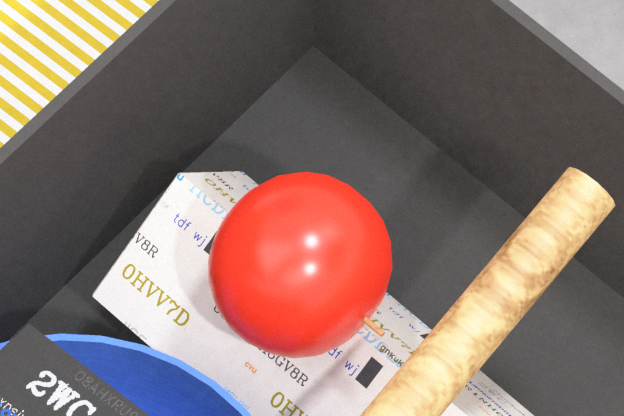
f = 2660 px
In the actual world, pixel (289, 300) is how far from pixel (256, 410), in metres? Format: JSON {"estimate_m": 0.1}
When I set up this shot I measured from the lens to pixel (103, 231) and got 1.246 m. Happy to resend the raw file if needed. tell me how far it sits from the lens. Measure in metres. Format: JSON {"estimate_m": 1.246}
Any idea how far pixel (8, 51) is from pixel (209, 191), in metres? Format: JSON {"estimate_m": 0.183}
